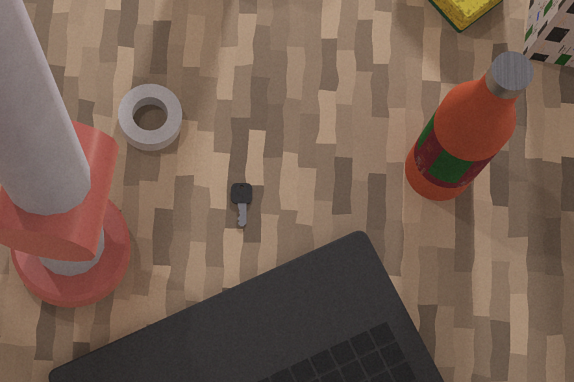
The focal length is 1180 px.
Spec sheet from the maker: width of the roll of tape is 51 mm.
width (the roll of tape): 51 mm
